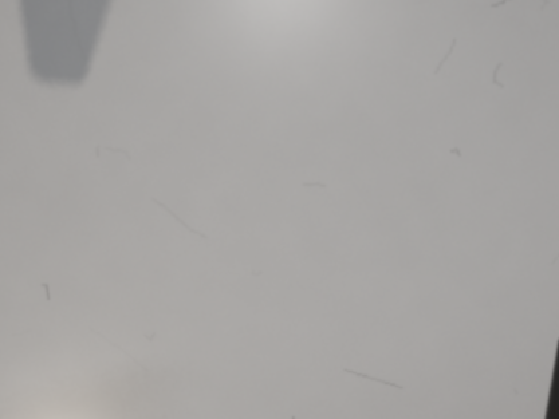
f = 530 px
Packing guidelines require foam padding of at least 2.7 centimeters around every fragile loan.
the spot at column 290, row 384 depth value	12.3 centimeters
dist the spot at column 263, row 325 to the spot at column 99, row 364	3.8 centimeters
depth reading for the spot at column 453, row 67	10.2 centimeters
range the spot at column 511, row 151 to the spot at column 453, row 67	2.1 centimeters
